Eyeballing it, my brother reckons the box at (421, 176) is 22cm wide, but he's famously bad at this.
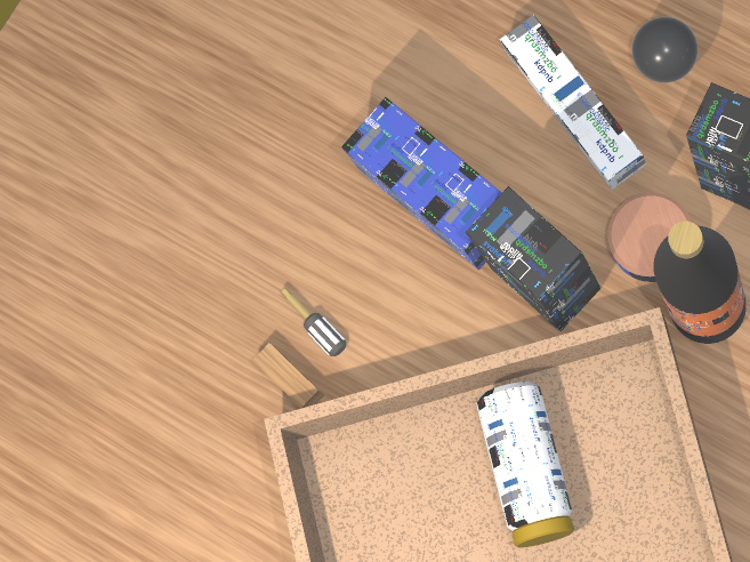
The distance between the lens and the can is 244cm.
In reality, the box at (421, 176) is 7cm wide.
